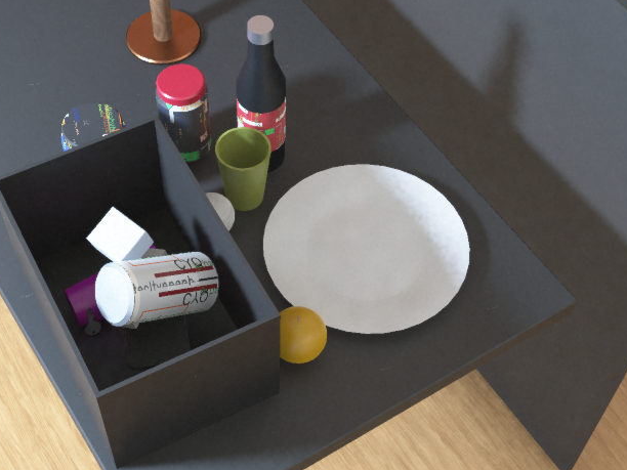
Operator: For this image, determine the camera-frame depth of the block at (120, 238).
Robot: Close to 1195 mm.
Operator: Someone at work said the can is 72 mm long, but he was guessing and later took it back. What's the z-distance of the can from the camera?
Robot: I'd estimate 1138 mm.
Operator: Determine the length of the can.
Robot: Estimated 133 mm.
